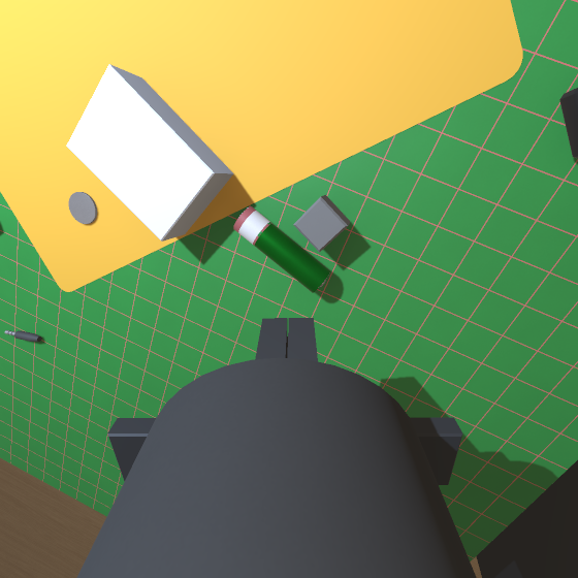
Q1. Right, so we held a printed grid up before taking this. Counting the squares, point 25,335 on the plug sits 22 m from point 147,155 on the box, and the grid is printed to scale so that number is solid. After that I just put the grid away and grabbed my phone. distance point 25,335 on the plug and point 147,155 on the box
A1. About 22.2 centimeters, going by the photo. Is 22 m a typo?

